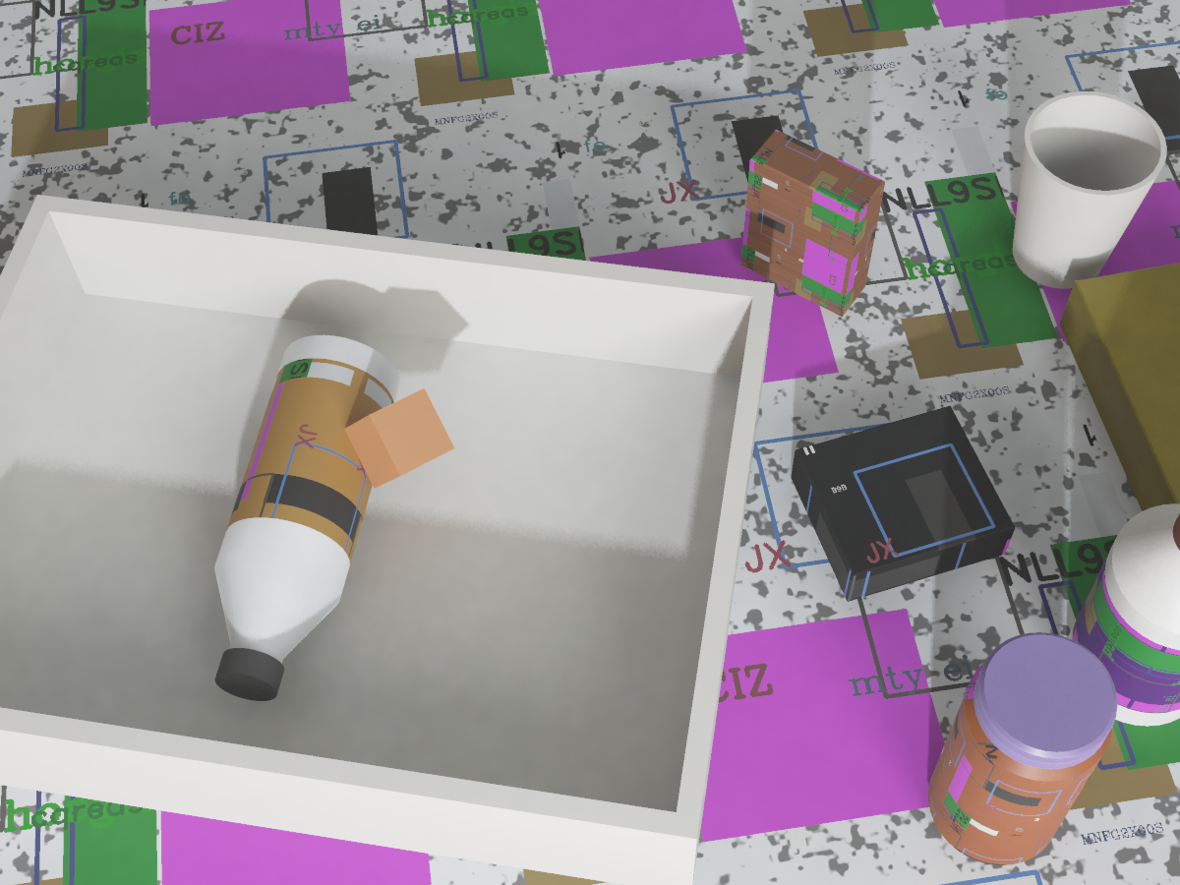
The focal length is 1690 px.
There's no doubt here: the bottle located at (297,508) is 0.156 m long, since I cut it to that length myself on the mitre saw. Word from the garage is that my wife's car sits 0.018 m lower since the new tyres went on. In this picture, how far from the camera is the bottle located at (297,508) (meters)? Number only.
0.668
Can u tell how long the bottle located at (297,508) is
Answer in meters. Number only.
0.156
